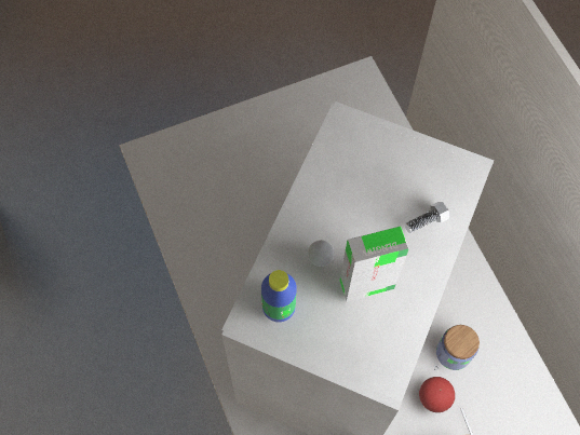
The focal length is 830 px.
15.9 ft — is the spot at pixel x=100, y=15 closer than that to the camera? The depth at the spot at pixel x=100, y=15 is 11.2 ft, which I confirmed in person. yes
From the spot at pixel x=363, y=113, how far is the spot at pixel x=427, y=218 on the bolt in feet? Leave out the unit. 0.8
